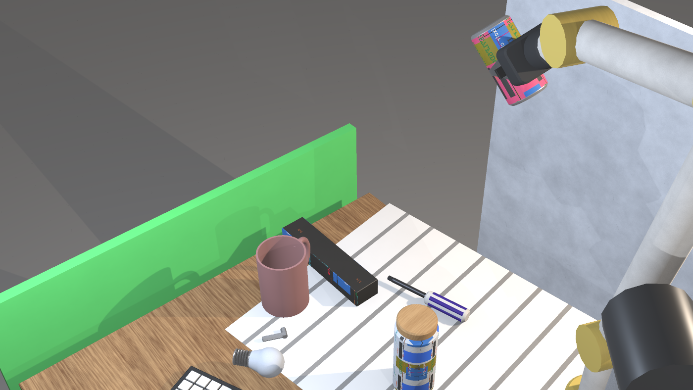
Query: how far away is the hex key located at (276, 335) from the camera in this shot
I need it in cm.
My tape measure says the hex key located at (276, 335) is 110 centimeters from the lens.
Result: 110
